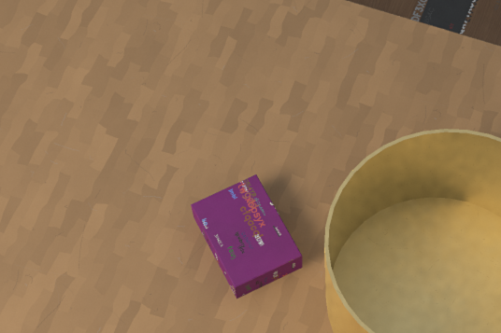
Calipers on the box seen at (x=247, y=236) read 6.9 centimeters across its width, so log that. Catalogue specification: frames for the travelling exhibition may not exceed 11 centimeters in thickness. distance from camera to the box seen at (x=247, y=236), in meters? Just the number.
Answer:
0.957
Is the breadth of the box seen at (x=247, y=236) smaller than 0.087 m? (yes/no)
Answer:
Yes.
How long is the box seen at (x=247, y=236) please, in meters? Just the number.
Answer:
0.097
